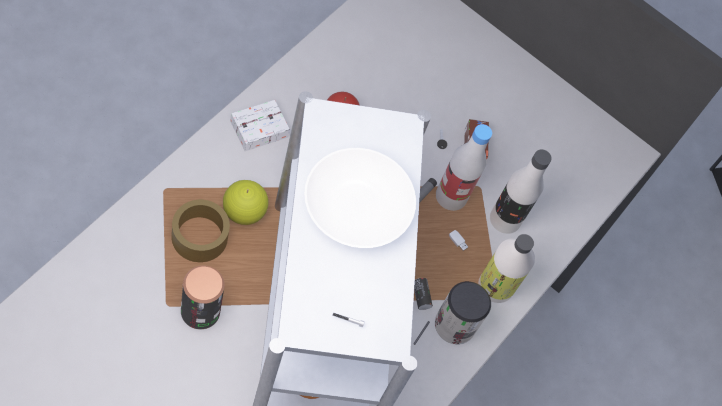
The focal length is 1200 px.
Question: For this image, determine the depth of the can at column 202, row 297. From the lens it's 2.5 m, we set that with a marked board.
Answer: The depth is 2.5 m.

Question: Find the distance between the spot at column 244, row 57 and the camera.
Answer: 4 m.

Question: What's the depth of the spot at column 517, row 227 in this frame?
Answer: The camera is 2.9 m from the spot at column 517, row 227.

